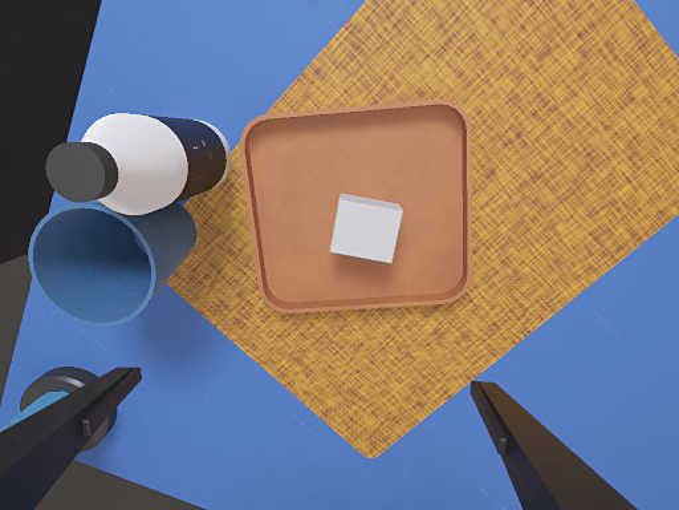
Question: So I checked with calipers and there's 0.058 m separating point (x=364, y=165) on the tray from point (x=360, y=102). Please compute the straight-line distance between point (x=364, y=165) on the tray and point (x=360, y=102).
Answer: Straight line: 0.058 m.

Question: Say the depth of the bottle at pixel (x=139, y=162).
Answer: It's 0.278 m away.

